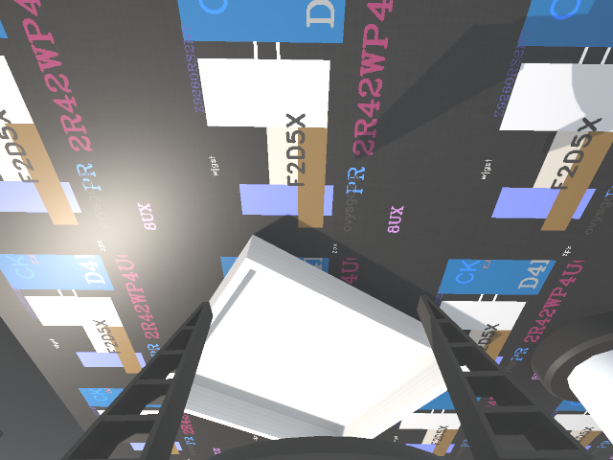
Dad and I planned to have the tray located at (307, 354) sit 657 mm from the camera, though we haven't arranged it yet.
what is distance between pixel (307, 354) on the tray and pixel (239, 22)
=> roughly 231 mm
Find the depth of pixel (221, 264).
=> roughly 206 mm
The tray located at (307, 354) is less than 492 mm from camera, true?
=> yes
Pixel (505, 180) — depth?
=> roughly 174 mm
